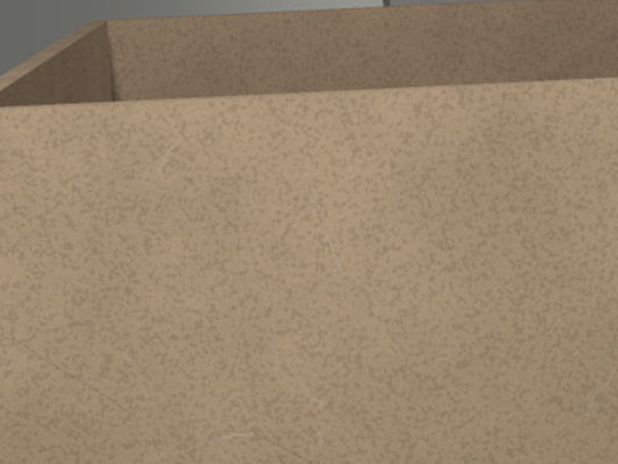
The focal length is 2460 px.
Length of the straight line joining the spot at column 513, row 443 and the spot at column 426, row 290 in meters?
0.04
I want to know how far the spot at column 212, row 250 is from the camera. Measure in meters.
0.542
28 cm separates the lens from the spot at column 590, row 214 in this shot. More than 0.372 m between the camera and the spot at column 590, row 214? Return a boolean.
false
